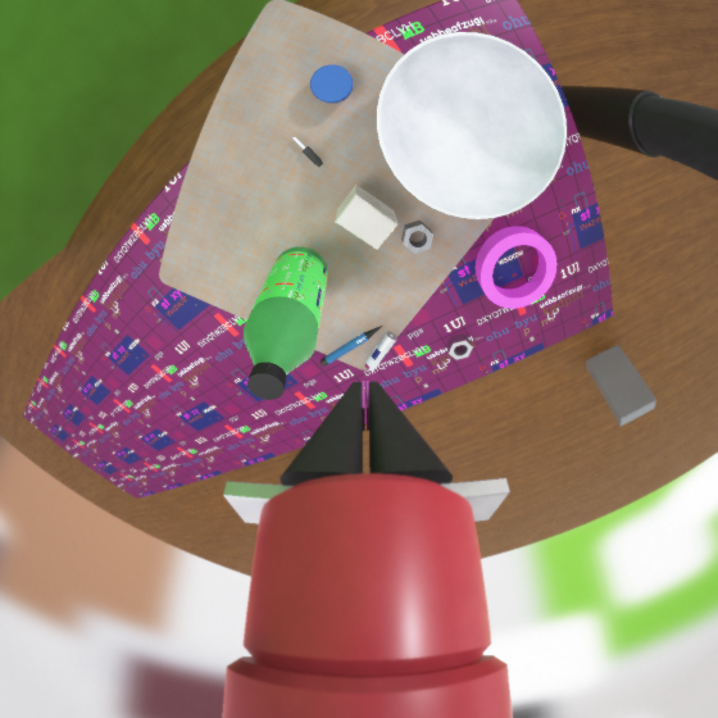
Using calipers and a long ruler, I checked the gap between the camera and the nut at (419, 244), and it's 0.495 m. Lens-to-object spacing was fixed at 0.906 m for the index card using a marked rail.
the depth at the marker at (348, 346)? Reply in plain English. Along the camera's viewing axis, the marker at (348, 346) is 0.627 m out.
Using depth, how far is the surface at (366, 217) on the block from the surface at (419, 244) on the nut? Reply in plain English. The surface at (366, 217) on the block and the surface at (419, 244) on the nut are 0.12 m apart.
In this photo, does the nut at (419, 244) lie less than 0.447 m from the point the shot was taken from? Nope.
